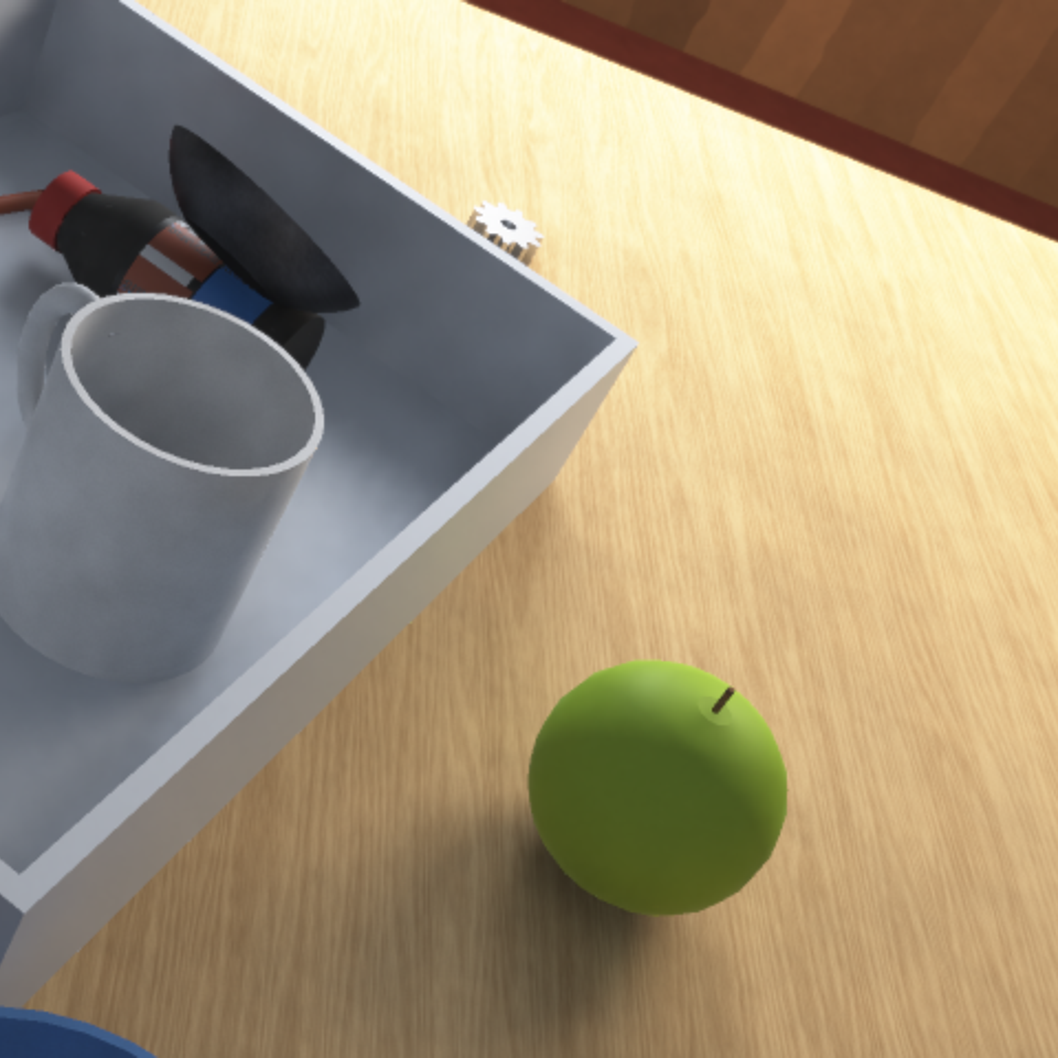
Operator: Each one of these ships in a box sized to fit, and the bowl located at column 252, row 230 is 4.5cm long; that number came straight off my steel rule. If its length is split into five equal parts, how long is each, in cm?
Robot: 0.9
